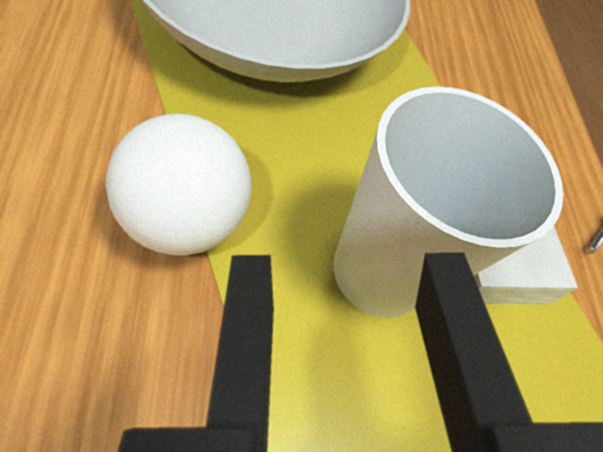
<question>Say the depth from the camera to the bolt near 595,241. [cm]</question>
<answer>32.3</answer>
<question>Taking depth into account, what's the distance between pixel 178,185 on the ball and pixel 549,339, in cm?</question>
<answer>21.9</answer>
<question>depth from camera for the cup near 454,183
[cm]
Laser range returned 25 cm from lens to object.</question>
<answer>25</answer>
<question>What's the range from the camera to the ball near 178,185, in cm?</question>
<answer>20.9</answer>
